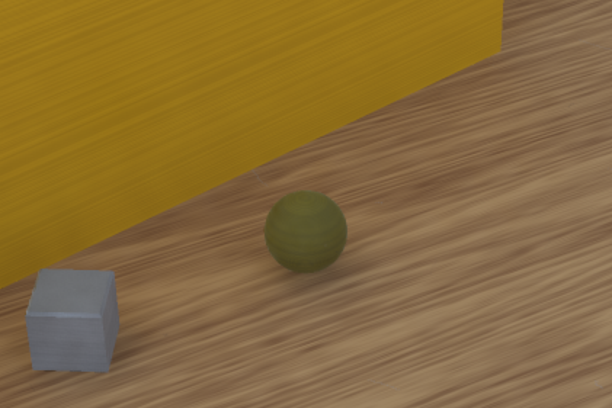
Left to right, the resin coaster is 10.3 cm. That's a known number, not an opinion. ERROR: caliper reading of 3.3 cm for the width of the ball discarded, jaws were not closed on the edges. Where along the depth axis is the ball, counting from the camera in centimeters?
85.9 cm
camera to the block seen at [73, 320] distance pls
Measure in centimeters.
80.5 cm
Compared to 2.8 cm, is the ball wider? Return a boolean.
True
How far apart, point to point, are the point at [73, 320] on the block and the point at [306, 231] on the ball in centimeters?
11.9 cm
